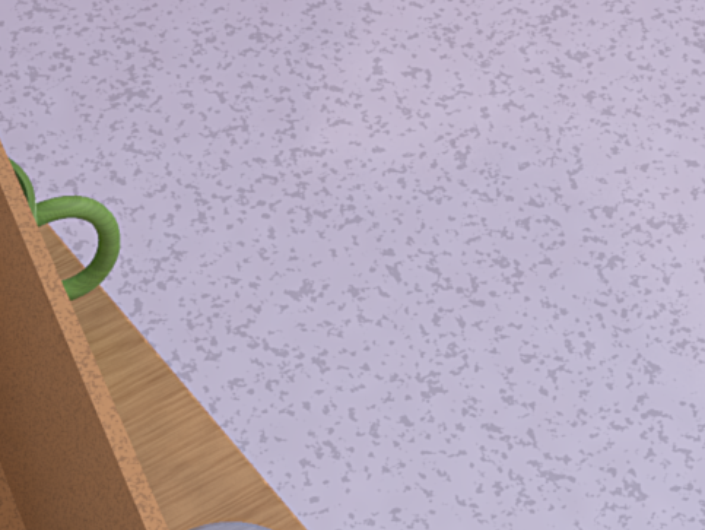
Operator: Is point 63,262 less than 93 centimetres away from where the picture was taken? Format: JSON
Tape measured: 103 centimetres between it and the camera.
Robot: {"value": false}
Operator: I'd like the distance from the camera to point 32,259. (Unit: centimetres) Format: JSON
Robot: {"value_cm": 74}
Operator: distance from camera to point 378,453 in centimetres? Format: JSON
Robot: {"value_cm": 211}
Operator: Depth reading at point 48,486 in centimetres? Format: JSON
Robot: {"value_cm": 83}
